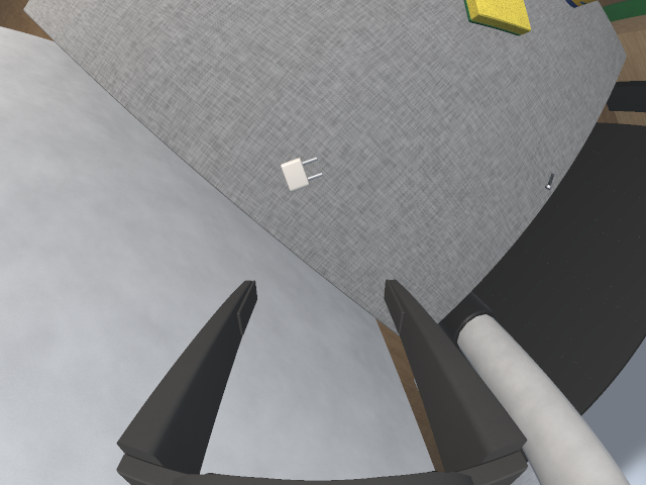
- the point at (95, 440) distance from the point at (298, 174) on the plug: 0.295 m.
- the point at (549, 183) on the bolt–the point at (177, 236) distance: 0.529 m.
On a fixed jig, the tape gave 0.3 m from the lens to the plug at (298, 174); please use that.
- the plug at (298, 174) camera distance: 0.3 m.
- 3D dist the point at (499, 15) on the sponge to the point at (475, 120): 0.164 m.
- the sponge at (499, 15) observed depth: 0.224 m.
